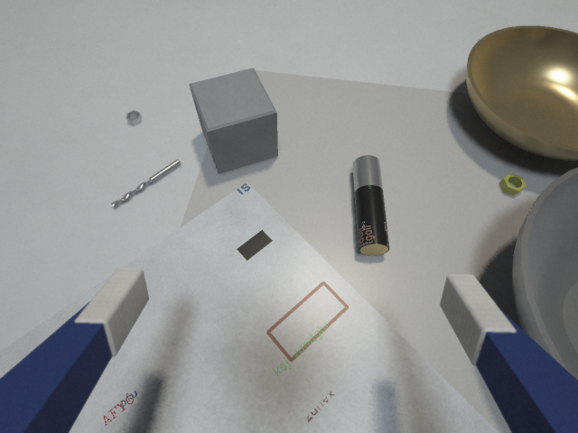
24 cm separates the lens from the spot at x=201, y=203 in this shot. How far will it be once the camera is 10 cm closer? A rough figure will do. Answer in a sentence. That would be 14 cm.
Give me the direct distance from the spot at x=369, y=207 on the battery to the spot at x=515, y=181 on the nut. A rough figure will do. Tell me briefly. 11 cm
